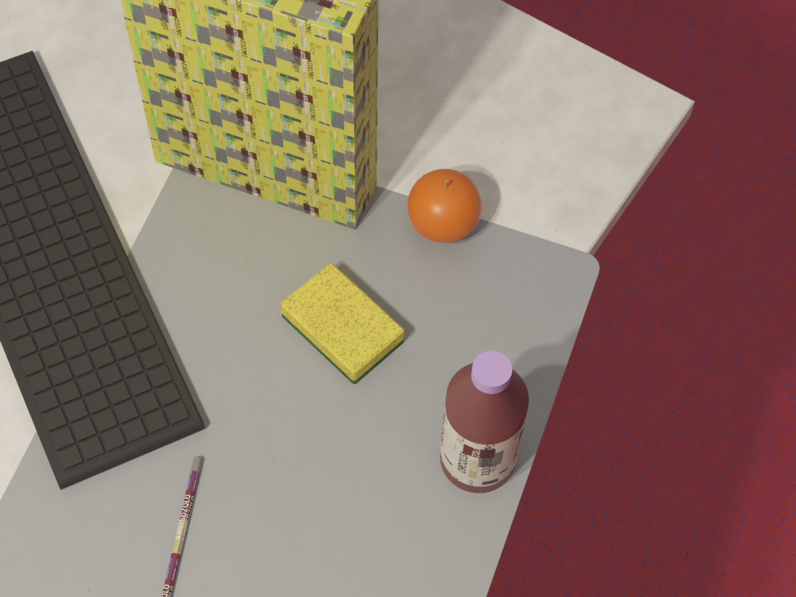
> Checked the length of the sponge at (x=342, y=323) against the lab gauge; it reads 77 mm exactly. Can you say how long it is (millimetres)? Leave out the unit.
77
